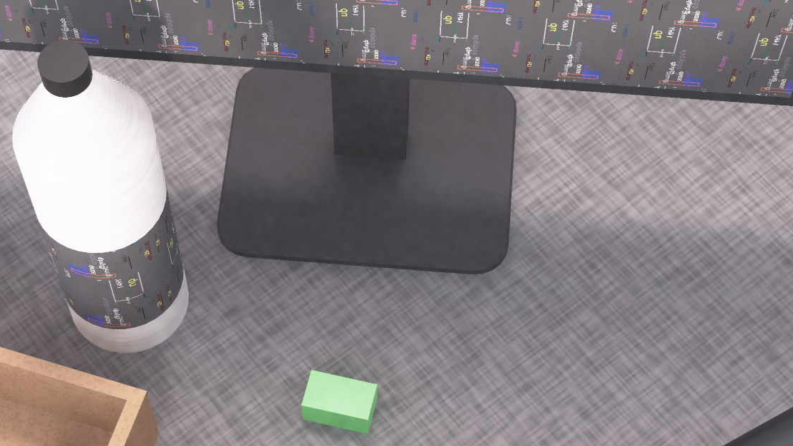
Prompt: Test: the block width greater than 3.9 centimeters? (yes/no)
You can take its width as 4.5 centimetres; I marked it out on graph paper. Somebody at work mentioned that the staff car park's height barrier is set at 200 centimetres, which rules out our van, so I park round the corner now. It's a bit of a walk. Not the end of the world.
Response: yes

